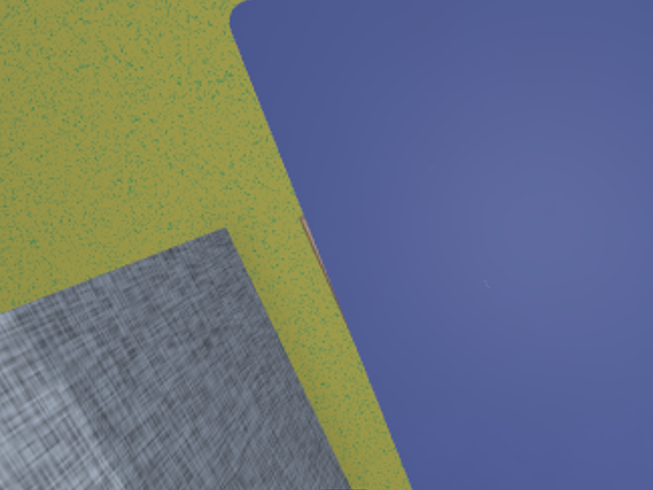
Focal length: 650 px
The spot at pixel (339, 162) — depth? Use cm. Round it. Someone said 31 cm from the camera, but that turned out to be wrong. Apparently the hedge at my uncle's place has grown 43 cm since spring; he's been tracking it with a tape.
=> 36 cm
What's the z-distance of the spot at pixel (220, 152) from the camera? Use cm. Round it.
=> 118 cm
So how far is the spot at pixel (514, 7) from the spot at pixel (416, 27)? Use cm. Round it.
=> 5 cm
